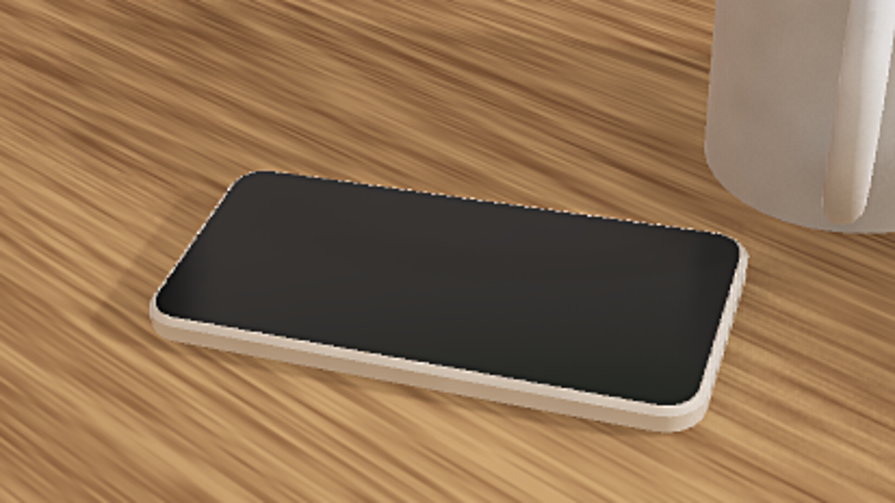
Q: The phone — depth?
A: 15in
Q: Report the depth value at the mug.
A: 14.4in
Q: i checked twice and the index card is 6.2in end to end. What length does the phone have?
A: 5.6in
